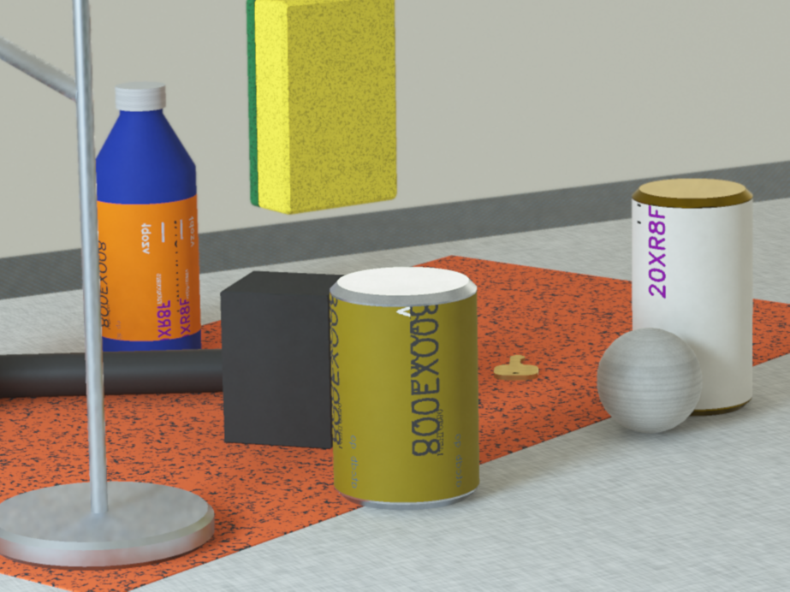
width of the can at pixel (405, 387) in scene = 0.07 m
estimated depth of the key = 1.93 m
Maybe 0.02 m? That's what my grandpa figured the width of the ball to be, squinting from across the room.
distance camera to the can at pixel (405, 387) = 1.64 m
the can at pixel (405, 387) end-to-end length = 0.12 m
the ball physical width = 0.06 m
